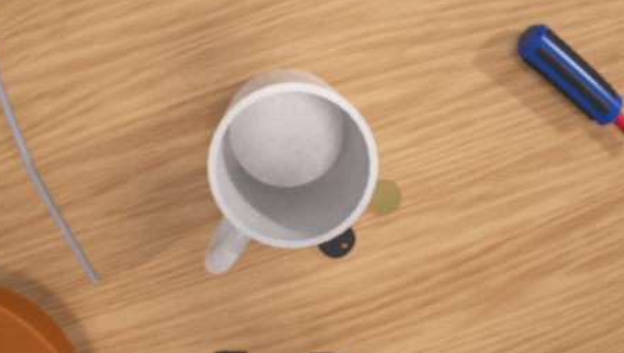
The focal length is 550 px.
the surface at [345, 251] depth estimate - 31.9 cm
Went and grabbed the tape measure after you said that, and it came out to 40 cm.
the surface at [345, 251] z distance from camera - 40 cm
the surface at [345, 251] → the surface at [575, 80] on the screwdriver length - 20.6 cm
